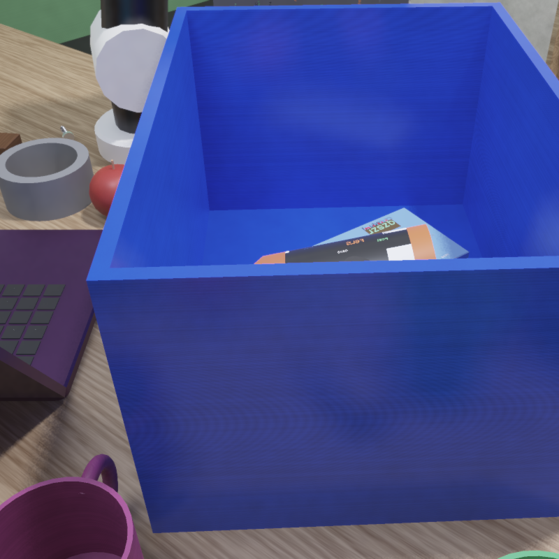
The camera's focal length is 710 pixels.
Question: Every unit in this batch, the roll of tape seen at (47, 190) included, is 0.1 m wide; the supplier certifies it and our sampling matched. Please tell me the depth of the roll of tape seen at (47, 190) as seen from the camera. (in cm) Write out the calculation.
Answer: True size ≈ 10.0 cm (given)
Edges: (0, 190), (92, 168)
Size in pixels = √((92 − 0)² + (190 − 168)²) = 95 px
Depth = focal length × true size ÷ size in pixels = 710 × 10.0 ÷ 95 = 74.7 cm
